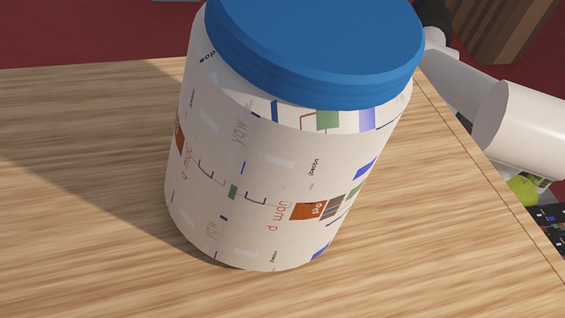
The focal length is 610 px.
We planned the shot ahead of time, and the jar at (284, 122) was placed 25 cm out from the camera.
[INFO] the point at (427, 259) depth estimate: 38 cm
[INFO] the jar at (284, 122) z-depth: 25 cm
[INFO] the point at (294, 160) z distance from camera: 26 cm
